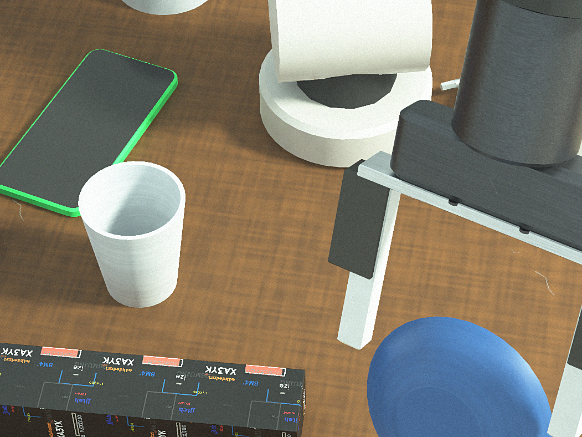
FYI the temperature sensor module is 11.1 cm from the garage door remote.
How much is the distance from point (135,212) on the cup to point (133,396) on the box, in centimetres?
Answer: The segment joining point (135,212) on the cup and point (133,396) on the box has a length of 14.4 cm.
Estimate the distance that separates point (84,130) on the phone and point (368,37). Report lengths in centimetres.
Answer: The direct distance between point (84,130) on the phone and point (368,37) works out to 21.9 cm.
